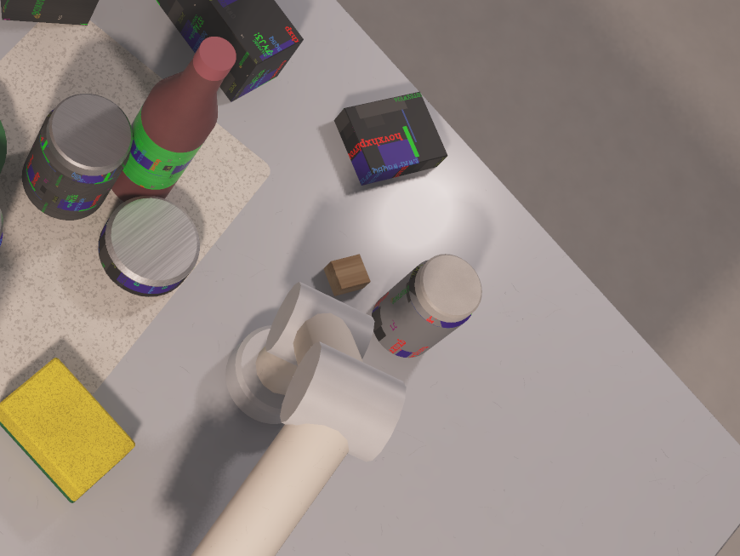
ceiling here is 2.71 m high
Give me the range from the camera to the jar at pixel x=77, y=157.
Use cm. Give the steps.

True size ≈ 7.5 cm
Edges: (36, 136), (118, 177)
Size in pixels = √((118 − 36)² + (177 − 136)²) = 92 px
Focal length ≈ 1530 px
Distance from the camera = focal length × true size ÷ size in pixels = 1530 × 7.5 ÷ 92 = 124.7 cm
